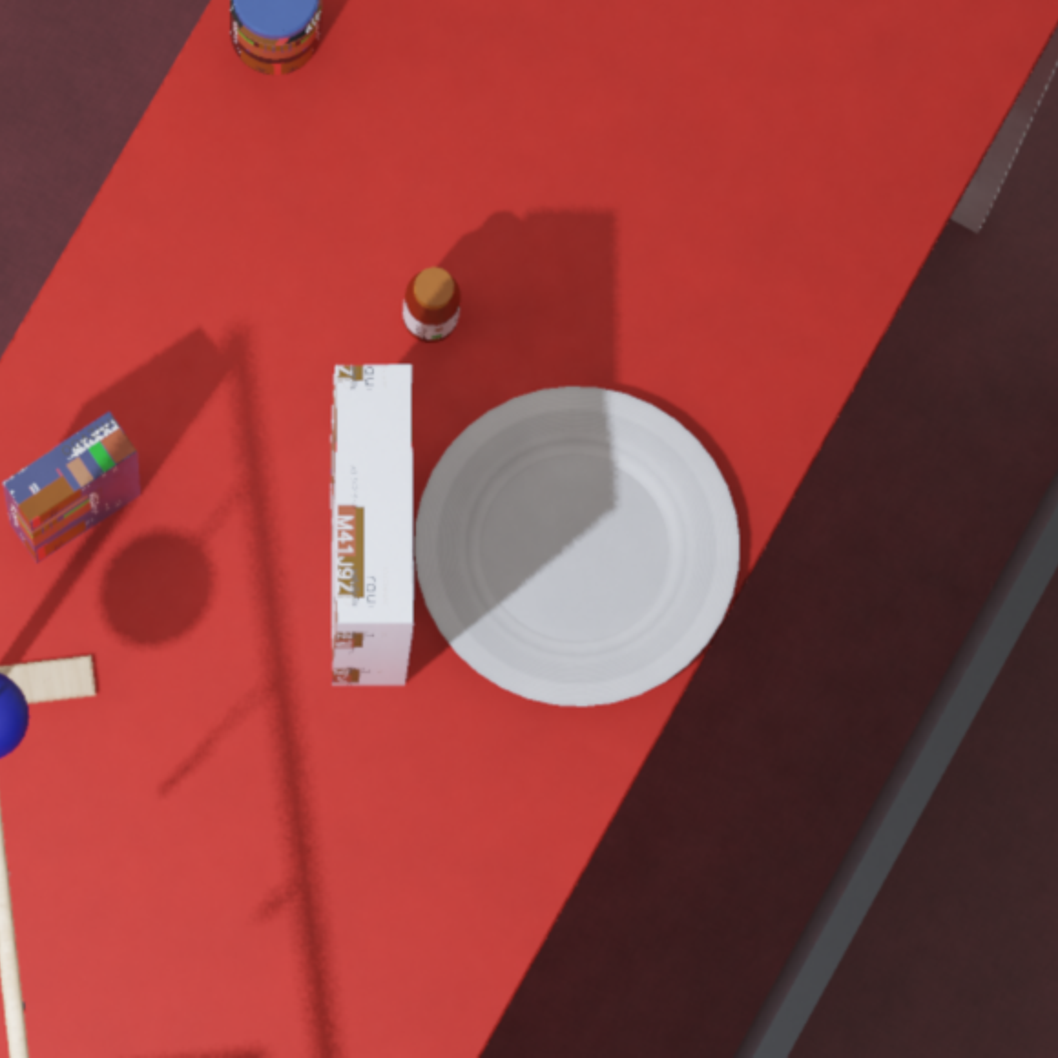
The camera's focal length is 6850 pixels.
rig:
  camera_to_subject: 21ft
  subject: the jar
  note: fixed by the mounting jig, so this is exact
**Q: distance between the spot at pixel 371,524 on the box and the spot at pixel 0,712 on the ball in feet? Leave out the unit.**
1.3

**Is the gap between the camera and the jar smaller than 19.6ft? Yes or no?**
No

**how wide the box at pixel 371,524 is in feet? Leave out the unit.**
0.2

